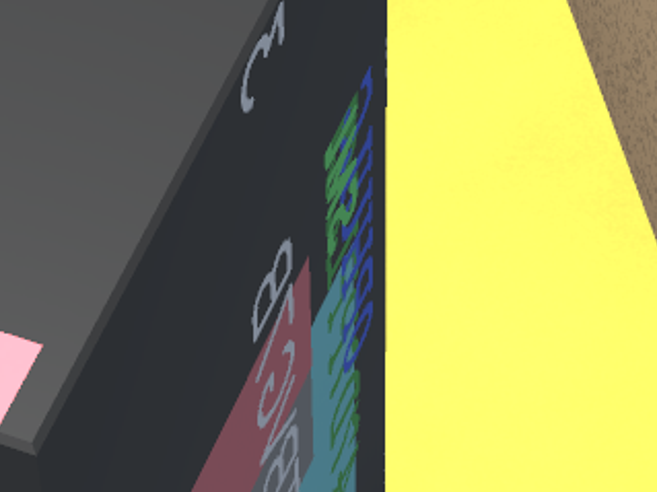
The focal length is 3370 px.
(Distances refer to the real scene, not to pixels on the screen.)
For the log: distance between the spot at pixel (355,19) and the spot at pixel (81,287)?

0.071 m

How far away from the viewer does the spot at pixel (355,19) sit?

0.395 m

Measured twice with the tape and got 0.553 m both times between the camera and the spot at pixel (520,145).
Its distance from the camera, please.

0.553 m

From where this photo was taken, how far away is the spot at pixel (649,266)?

0.538 m

